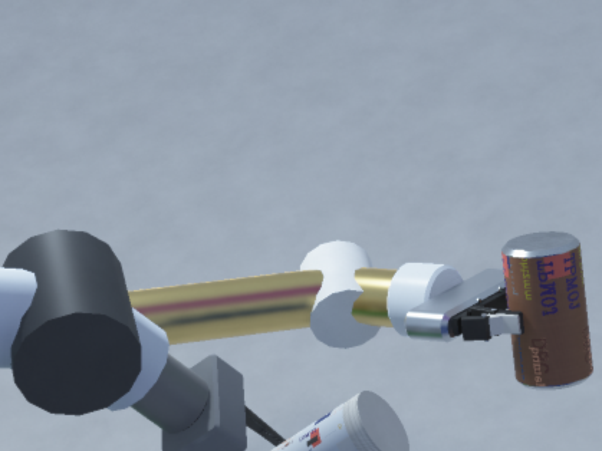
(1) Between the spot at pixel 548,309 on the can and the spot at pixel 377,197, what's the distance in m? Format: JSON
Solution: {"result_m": 1.68}
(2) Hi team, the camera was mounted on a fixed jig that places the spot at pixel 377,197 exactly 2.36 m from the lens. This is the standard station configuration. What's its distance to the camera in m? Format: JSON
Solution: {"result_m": 2.36}
